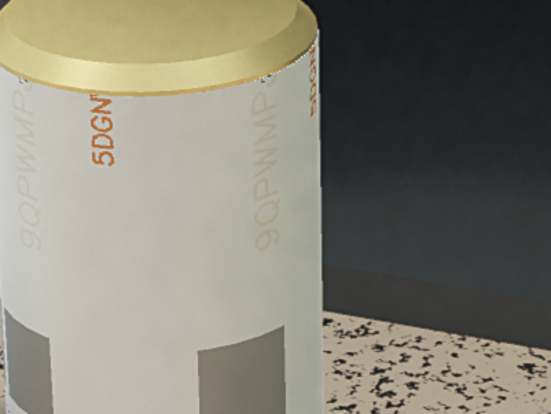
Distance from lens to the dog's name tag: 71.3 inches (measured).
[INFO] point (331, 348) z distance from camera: 30.8 inches
